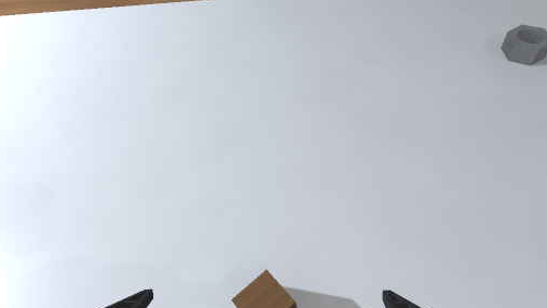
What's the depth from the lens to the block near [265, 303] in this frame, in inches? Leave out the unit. 7.6
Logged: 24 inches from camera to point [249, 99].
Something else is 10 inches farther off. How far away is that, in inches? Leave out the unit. 34
